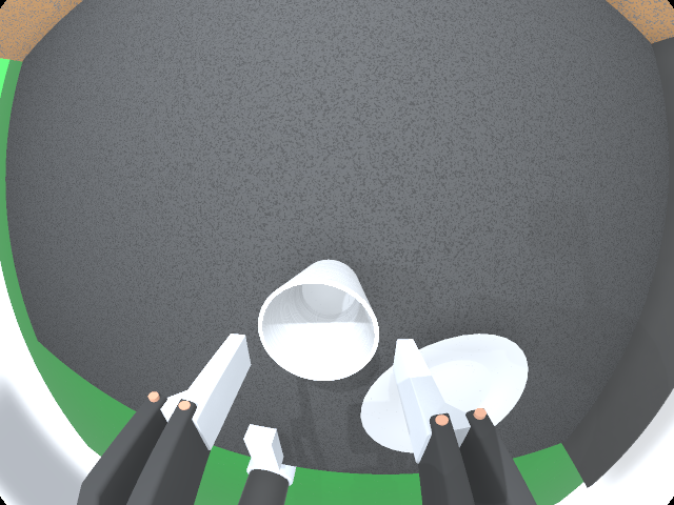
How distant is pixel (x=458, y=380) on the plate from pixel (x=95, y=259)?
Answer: approx. 0.536 meters
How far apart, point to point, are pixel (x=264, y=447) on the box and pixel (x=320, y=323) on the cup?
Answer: approx. 0.239 meters
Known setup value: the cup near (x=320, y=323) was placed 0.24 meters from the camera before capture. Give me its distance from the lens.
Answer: 0.24 meters
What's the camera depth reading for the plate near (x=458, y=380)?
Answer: approx. 0.268 meters
